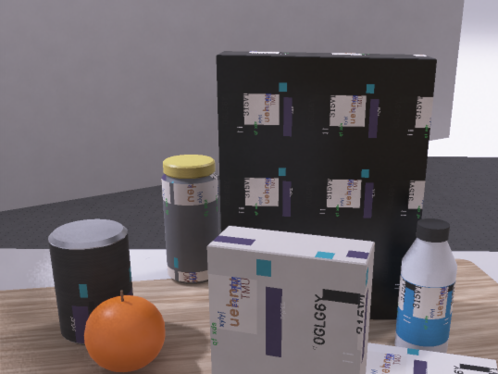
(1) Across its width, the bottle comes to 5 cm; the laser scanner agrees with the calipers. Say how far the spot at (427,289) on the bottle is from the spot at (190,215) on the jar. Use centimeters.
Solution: Straight line: 28.6 cm.
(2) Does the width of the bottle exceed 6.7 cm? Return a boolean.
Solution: false
